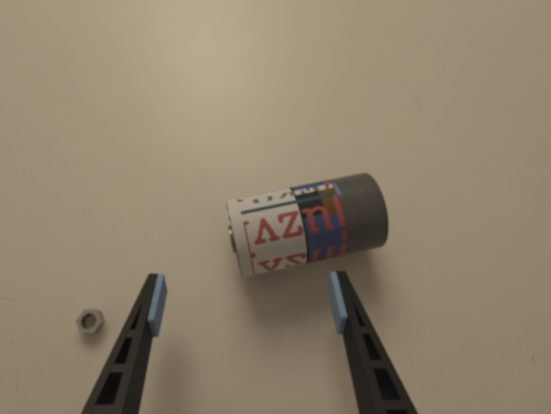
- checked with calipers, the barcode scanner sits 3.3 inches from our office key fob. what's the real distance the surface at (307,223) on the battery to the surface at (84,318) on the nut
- 4.1 inches
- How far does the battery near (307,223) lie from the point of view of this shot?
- 5.8 inches
